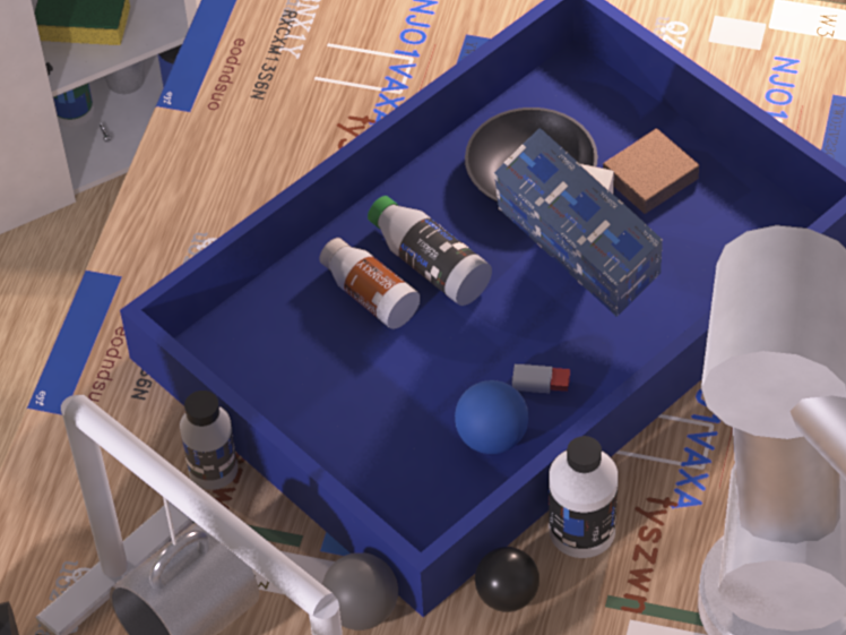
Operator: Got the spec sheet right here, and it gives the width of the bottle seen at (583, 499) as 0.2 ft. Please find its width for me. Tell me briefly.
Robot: 0.2 ft
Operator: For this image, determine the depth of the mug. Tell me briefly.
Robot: 7.3 ft.
